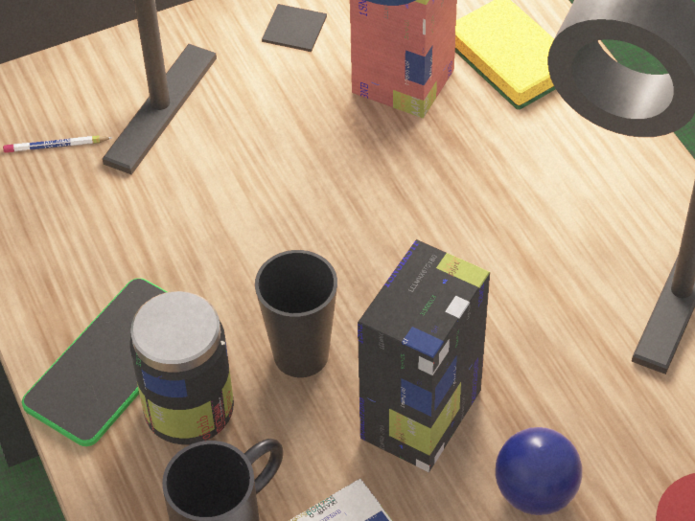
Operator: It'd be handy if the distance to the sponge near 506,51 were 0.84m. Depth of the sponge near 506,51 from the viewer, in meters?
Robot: 1.59
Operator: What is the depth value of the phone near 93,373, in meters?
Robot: 1.4
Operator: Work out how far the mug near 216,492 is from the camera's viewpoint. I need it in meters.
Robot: 1.33
